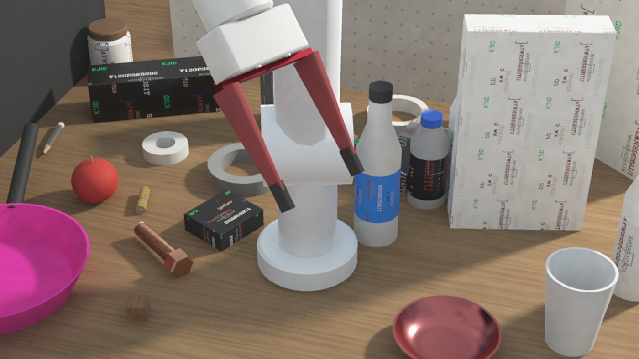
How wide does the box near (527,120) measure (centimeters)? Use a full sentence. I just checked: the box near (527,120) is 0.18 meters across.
For the box near (527,120), the width is 18 cm.
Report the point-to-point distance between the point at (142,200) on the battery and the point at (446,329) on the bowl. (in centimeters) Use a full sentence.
The Euclidean distance from the point at (142,200) on the battery to the point at (446,329) on the bowl measures 46.5 cm.
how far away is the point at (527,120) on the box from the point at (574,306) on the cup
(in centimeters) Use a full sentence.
Between the point at (574,306) on the cup and the point at (527,120) on the box, the distance is 26.5 cm.
